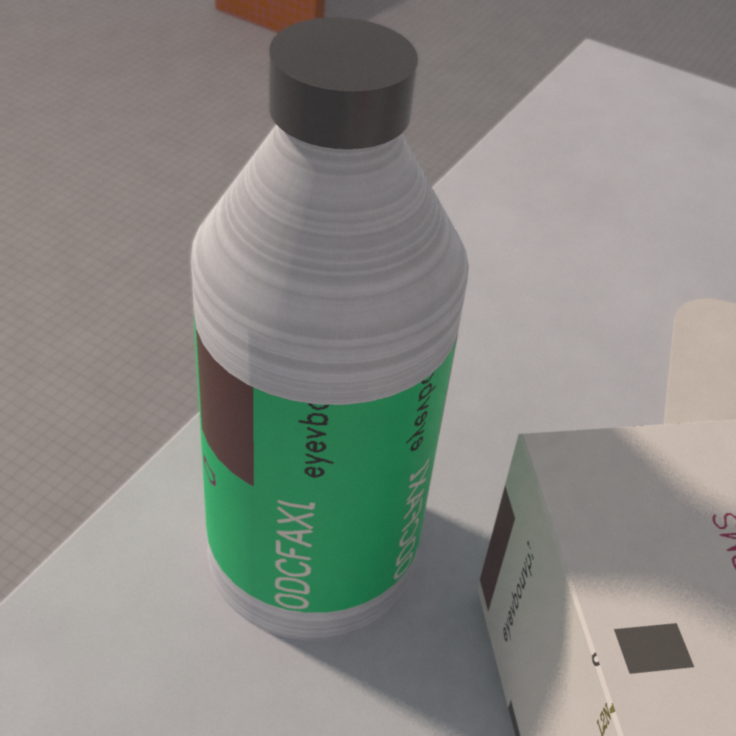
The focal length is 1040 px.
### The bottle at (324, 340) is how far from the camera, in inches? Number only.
8.8

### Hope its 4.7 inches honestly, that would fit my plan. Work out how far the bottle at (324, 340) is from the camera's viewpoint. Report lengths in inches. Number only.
8.8

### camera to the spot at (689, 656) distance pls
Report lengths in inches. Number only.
8.9

